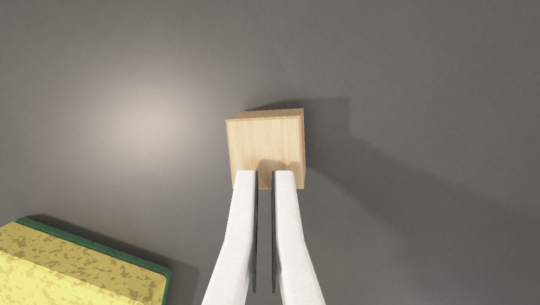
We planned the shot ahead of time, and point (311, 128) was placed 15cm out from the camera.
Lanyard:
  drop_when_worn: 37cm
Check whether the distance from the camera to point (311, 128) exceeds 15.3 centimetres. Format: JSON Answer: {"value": false}
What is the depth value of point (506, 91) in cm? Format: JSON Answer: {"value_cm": 13.3}
